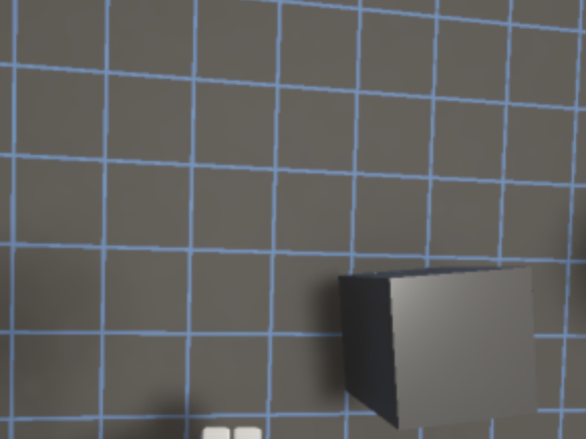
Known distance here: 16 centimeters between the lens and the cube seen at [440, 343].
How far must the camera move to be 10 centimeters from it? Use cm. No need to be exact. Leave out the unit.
6
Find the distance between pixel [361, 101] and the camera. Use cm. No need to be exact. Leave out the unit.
22
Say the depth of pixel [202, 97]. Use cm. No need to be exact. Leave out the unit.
20
